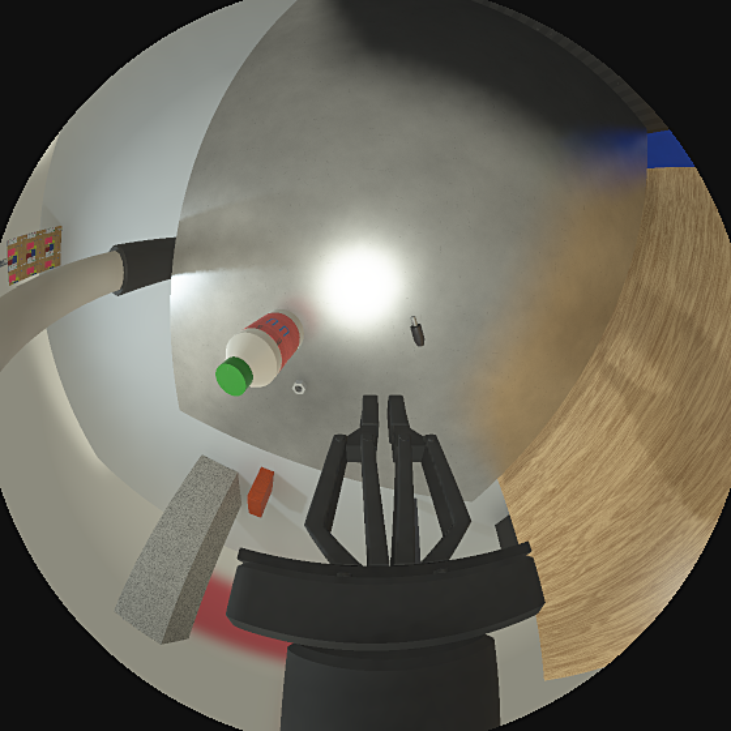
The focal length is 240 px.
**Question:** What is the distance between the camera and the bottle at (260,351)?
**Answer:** about 18.7 centimeters

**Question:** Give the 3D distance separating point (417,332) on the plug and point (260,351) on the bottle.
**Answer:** about 15.7 centimeters

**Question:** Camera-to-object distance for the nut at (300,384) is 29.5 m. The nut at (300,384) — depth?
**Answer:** About 29.5 centimeters, going by the photo. Is 29.5 m a typo?

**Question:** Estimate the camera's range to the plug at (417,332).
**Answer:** about 24.9 centimeters

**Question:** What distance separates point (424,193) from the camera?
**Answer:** about 19.2 centimeters

